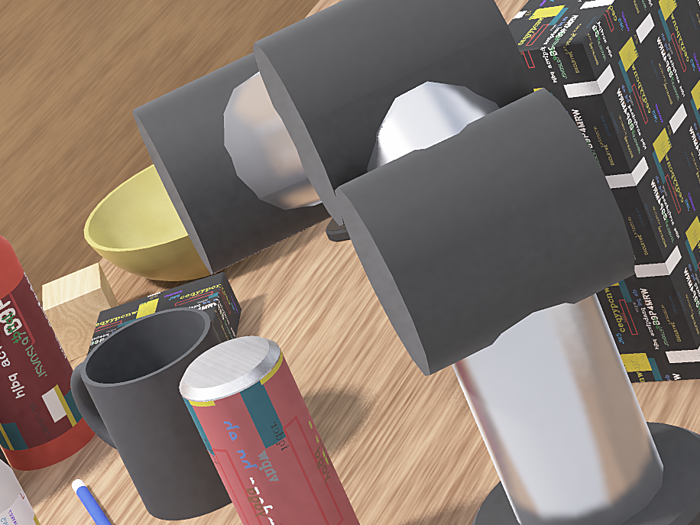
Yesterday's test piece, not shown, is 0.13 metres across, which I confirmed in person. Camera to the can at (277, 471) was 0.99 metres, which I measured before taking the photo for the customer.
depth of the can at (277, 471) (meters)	0.99
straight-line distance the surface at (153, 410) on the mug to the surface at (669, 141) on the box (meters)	0.23
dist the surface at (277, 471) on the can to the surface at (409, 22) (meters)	0.17
